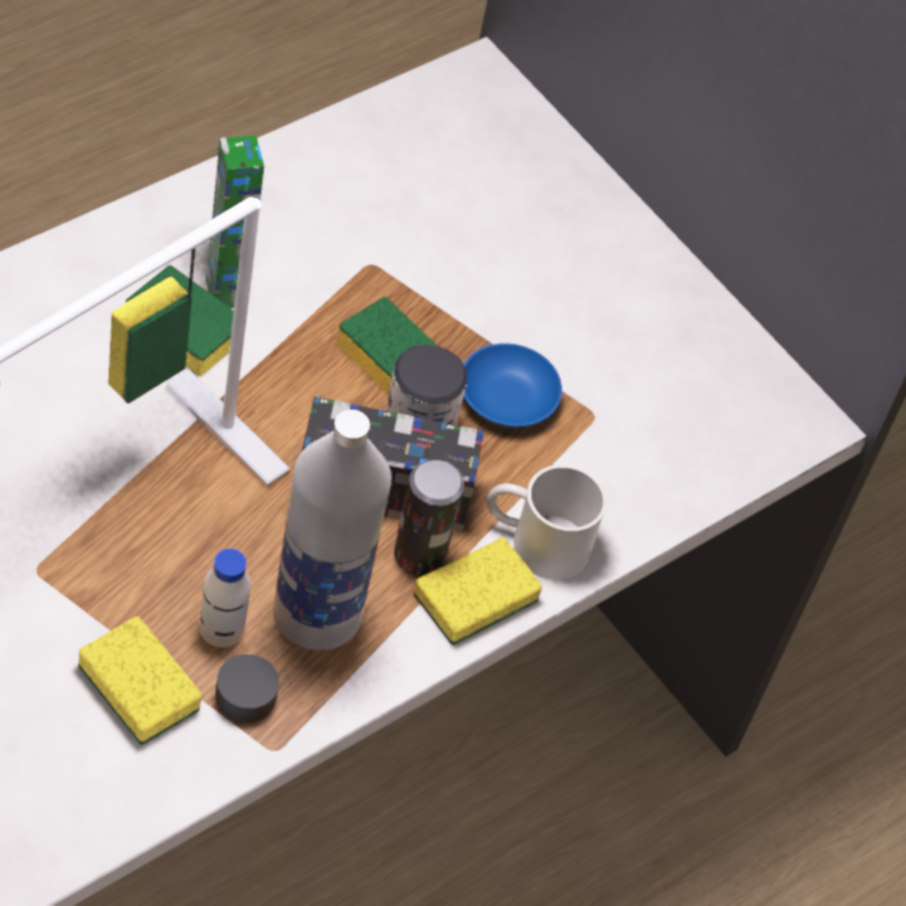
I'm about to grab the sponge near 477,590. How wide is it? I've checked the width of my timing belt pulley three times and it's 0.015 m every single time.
0.08 m

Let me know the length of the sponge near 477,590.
0.11 m

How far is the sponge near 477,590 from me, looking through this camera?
2.46 m

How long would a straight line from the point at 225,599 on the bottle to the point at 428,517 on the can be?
0.21 m

